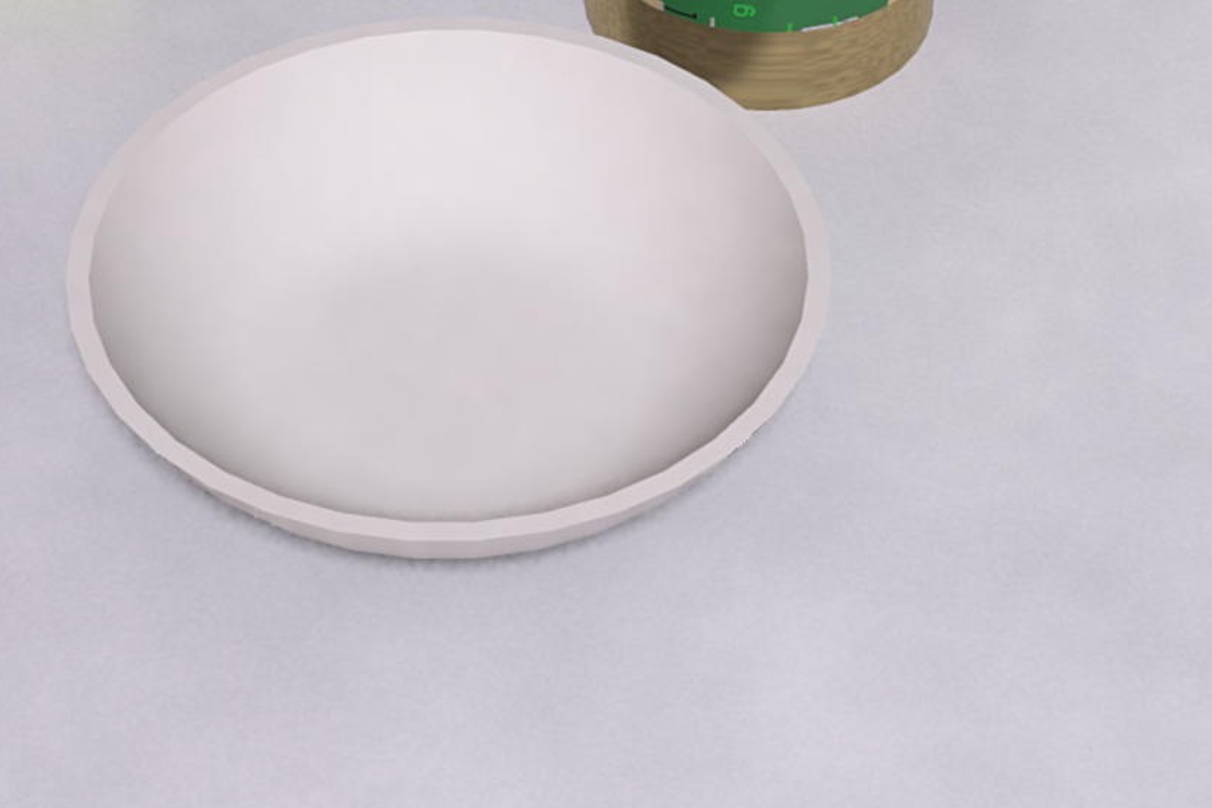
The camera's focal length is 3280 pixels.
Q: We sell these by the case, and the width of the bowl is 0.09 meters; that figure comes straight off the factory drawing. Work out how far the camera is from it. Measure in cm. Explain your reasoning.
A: Actual size ≈ 9.0 cm, as given
Endpoints: (67, 288), (830, 288)
Apparent size = 830 − 67 = 763 px
Depth = focal length × actual size ÷ apparent size = 3280 × 9.0 ÷ 763 = 38.7 cm
